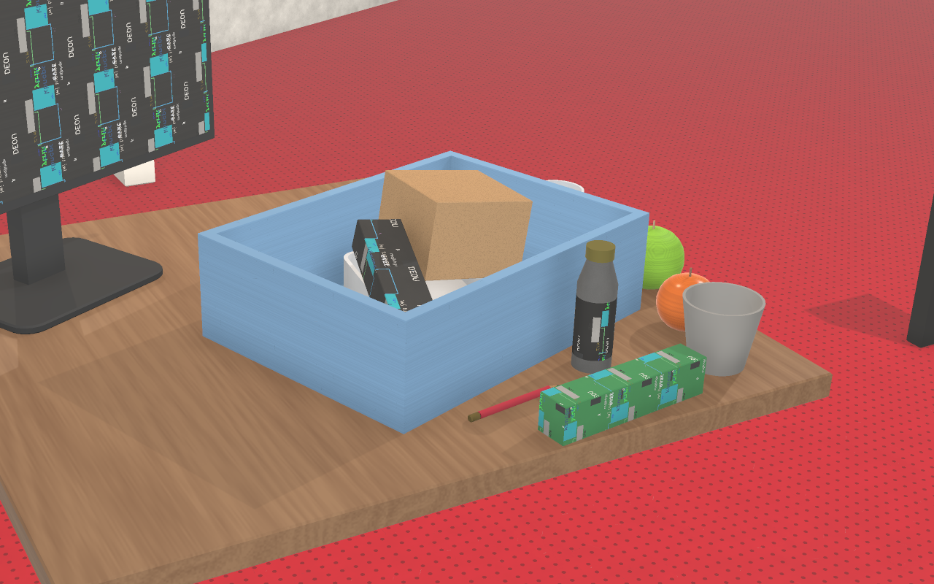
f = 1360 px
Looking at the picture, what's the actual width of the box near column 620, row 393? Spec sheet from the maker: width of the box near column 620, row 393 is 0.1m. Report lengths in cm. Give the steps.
Physical size = 10.0 cm (from the question)
No estimate is needed, so the answer is 10.0 cm.
